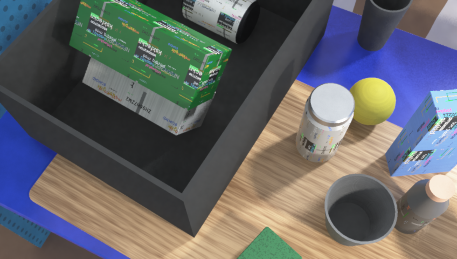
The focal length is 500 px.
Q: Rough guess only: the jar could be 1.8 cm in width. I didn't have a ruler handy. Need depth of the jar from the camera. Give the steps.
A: Actual size: about 6.0 cm
Endpoints: (303, 112), (345, 132)
Size in the image = sqrt((345 - 303)^2 + (132 - 112)^2) = 47 px
Depth = focal length * actual size / size in the image = 500 * 6.0 / 47 = 63.8 cm
